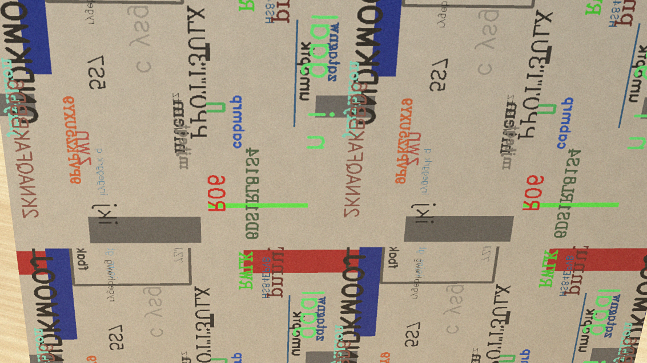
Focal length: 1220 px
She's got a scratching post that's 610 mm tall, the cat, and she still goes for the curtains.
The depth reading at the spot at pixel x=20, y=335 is 457 mm.
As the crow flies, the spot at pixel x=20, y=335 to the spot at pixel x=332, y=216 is 196 mm.
